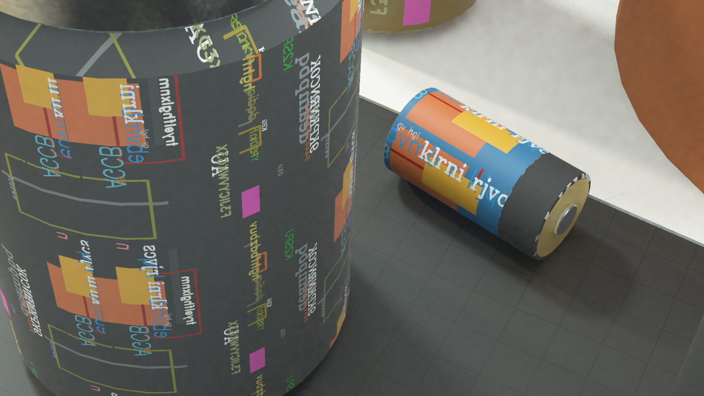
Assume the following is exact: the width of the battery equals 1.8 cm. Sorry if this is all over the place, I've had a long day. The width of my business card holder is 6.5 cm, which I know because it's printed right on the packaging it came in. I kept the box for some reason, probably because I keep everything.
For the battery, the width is 1.8 cm.
